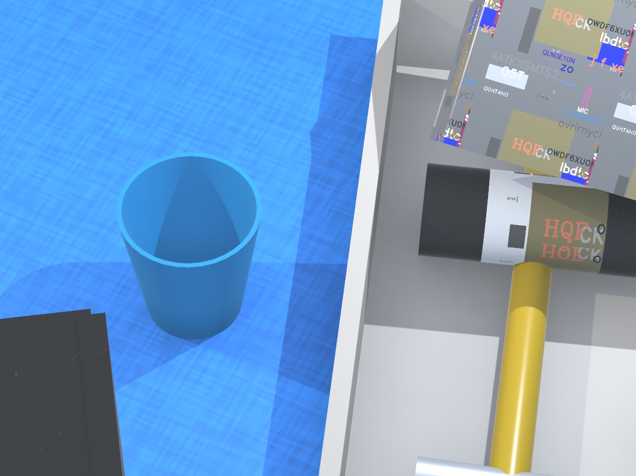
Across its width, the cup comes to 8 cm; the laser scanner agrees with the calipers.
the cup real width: 8 cm
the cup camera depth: 127 cm
